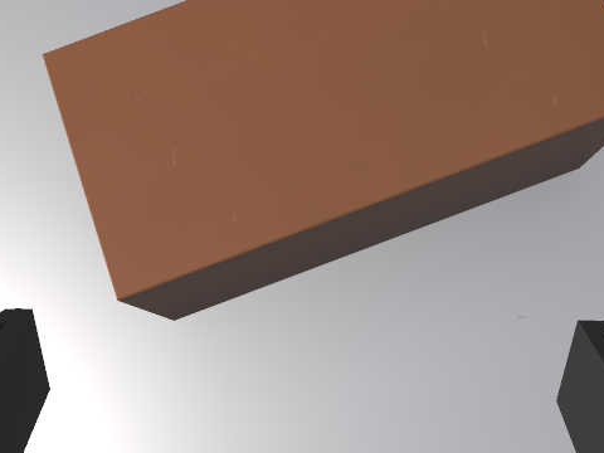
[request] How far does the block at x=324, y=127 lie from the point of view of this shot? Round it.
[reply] 16 cm or so.
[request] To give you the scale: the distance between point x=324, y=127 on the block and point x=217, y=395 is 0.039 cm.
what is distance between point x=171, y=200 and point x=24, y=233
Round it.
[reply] Just about 8 cm.
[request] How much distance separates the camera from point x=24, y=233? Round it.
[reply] It's about 21 cm away.
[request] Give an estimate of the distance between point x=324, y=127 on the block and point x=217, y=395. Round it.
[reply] Roughly 9 cm. The 0.039 cm figure must have the wrong number or unit.
